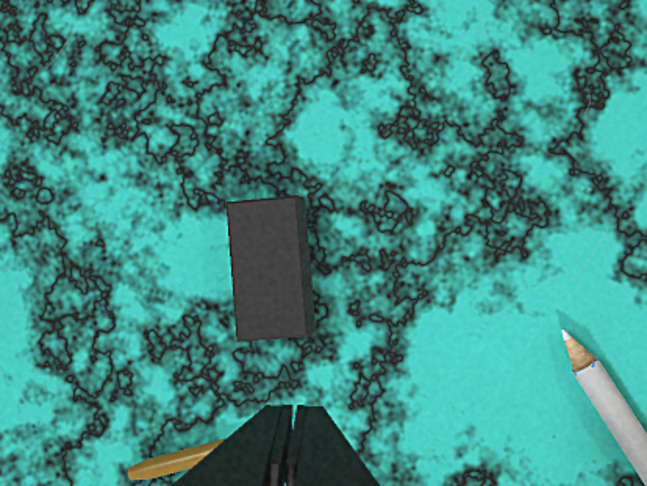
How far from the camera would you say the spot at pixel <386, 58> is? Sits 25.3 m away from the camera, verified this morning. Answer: About 25.3 centimeters, going by the photo. Is 25.3 m a typo?
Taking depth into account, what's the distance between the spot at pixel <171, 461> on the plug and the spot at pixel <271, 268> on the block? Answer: About 8.3 centimeters
